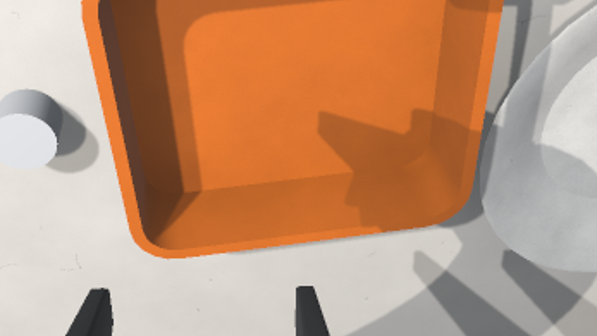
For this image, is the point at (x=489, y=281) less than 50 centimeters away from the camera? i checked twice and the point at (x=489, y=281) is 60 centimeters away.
no
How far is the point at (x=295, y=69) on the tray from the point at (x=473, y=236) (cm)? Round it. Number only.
23
